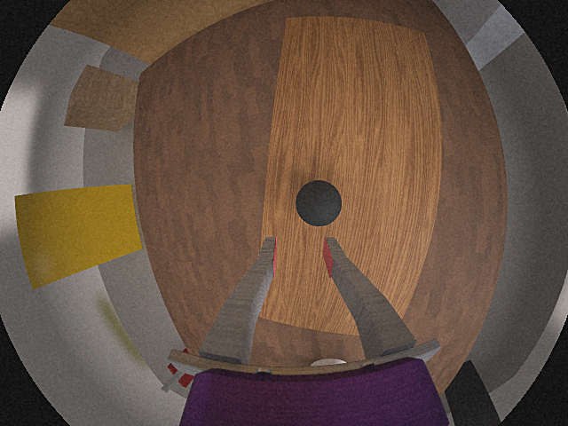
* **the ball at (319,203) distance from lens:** 0.2 m
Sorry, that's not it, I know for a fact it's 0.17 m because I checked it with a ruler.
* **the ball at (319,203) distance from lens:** 0.17 m
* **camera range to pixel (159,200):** 0.29 m
